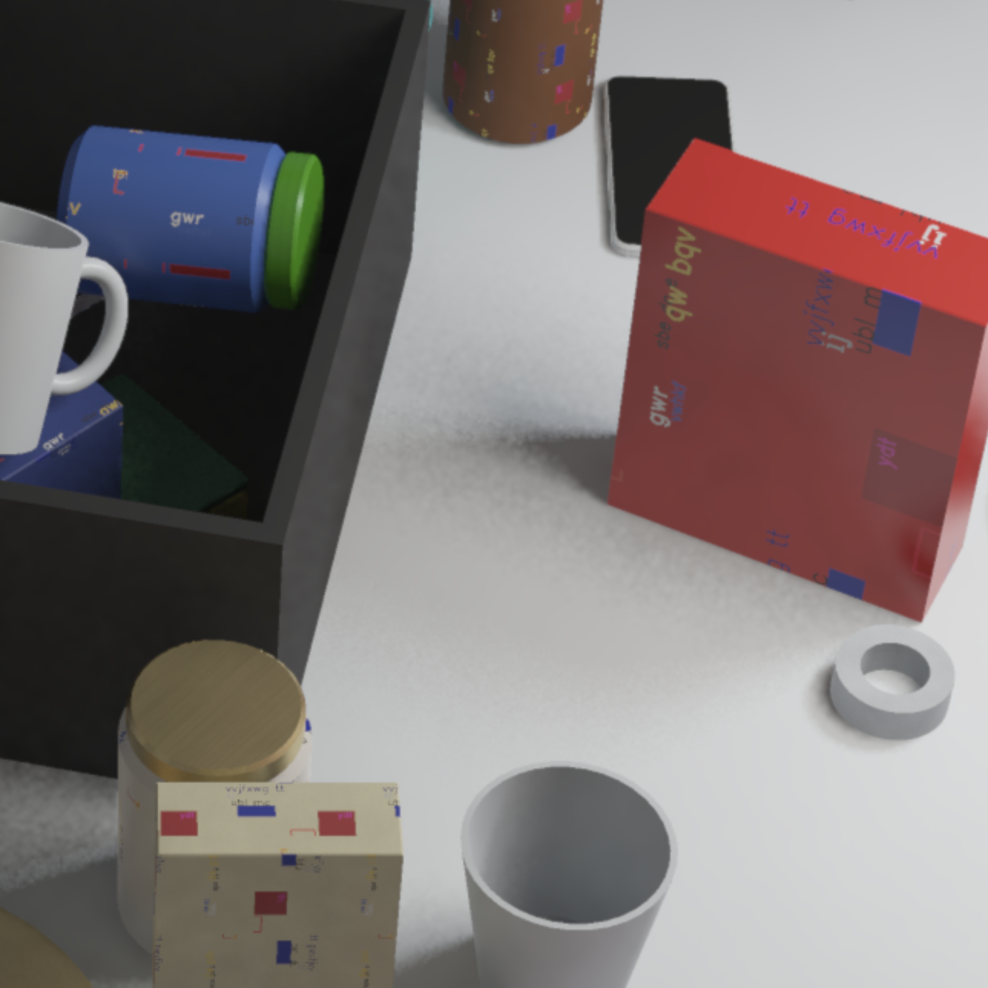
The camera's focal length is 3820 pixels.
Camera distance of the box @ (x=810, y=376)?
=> 5.7 ft.
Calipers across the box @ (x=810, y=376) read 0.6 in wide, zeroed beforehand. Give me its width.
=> Roughly 0.6 ft. The 0.6 in figure must have the wrong number or unit.
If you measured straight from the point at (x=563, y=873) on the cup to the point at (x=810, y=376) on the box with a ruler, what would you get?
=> 0.9 ft.
